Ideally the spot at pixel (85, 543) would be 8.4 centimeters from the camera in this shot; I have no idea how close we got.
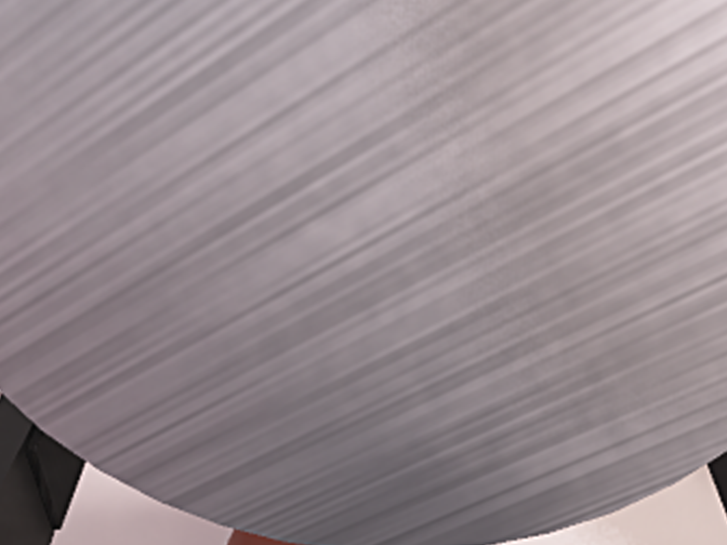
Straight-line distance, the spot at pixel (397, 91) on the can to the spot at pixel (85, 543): 25.3 centimeters.
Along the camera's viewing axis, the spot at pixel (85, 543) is 26.6 centimeters out.
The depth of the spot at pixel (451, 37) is 4.4 centimeters.
